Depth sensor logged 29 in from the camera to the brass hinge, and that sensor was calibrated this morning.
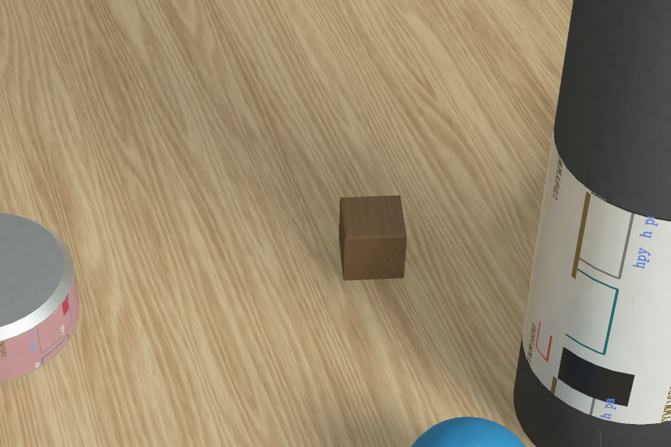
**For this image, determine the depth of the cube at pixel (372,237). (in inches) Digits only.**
28.3

